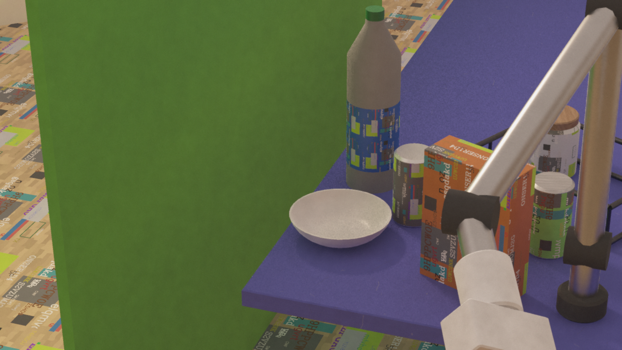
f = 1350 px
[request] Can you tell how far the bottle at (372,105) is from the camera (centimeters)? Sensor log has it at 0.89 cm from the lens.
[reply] It looks closer to 218 cm, so I'd double-check that 0.89 cm.
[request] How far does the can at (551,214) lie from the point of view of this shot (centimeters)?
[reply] Somewhere near 202 cm.
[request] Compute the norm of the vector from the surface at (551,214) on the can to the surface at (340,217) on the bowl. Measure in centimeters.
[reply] Around 35 cm.
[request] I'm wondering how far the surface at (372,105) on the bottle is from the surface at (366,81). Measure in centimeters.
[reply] approx 4 cm
